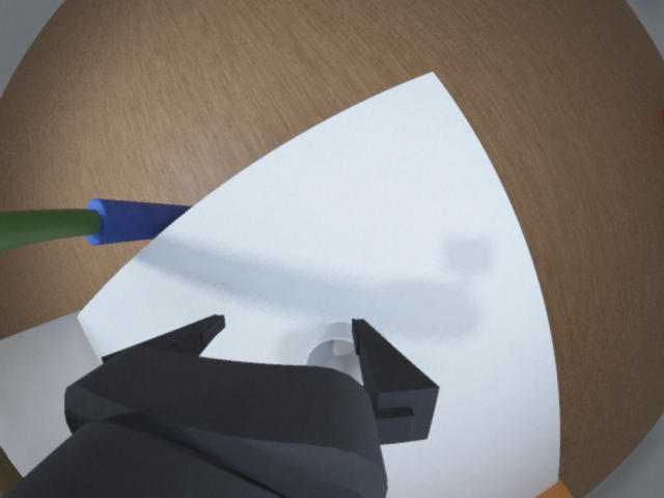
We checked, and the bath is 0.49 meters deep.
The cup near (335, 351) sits 0.36 meters from the camera.
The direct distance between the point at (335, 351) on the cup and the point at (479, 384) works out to 0.26 meters.
